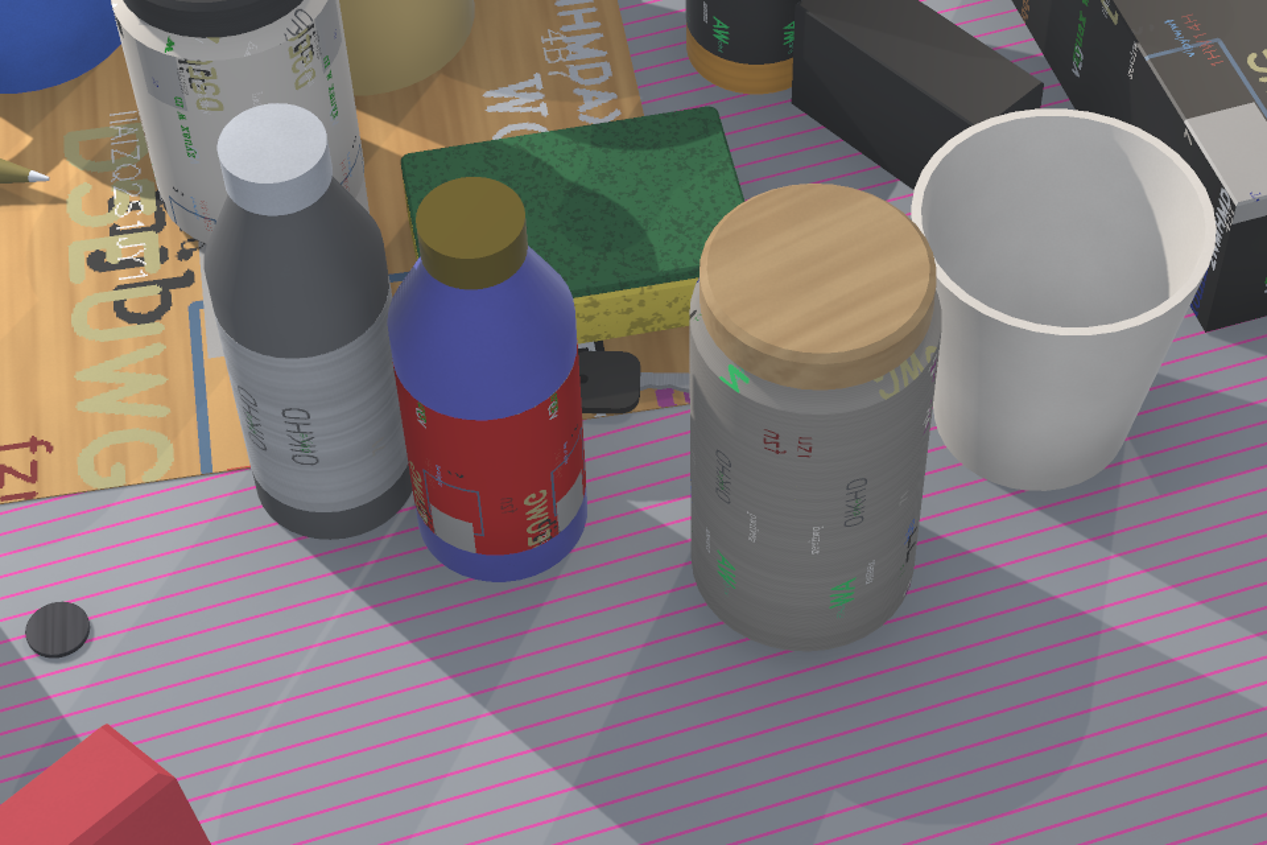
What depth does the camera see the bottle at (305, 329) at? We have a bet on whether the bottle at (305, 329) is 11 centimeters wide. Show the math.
Actual span ≈ 5.0 cm
Edges: (221, 340), (390, 302)
Apparent span = √((390 - 221)² + (340 - 302)²) = 173 px
Focal length ≈ 2570 px
Distance = focal length · actual span / apparent span = 2570 · 5.0 / 173 = 74.3 cm
